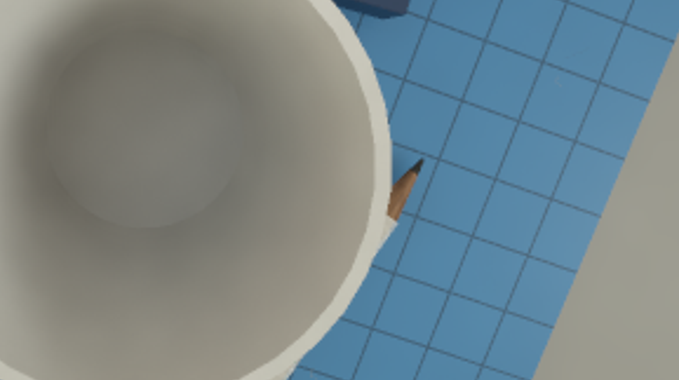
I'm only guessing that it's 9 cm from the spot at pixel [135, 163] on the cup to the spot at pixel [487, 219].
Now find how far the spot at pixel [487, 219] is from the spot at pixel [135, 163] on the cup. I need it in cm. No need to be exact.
11 cm.
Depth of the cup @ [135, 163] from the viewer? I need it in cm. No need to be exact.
25 cm.
